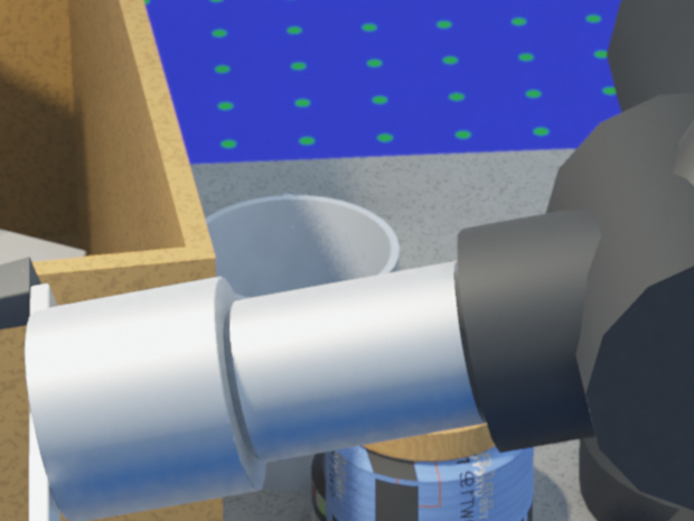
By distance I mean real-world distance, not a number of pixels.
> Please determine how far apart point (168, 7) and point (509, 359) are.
2.31 m.
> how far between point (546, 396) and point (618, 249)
0.05 m.
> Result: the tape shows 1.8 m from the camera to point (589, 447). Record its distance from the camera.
1.8 m.
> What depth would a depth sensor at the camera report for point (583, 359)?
1.34 m.
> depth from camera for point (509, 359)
1.35 m.
